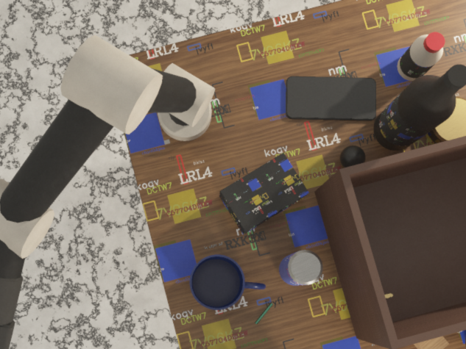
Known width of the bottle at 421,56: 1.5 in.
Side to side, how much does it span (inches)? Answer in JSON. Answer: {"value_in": 1.5}
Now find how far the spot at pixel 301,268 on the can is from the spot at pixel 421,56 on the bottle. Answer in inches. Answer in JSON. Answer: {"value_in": 12.3}
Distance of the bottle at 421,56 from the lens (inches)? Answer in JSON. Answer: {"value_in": 33.6}
